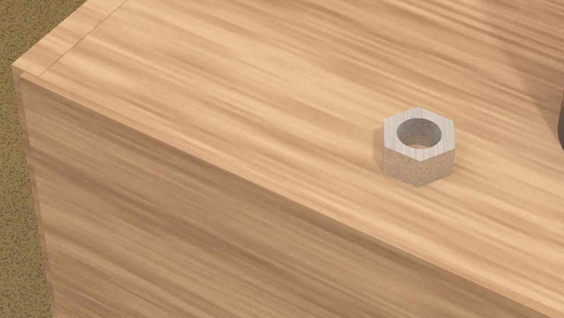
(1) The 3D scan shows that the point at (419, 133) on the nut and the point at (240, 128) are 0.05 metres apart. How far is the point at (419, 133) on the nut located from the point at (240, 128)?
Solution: 0.05 metres
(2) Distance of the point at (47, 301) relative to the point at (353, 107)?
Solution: 0.485 metres
